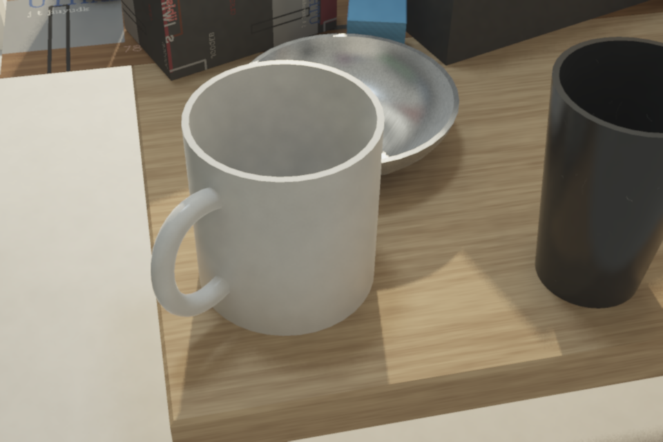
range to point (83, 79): 1.662 m
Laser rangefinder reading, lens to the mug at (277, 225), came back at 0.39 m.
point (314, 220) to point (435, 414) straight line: 0.117 m
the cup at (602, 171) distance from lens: 0.39 m
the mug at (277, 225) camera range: 0.39 m
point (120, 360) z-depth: 1.211 m
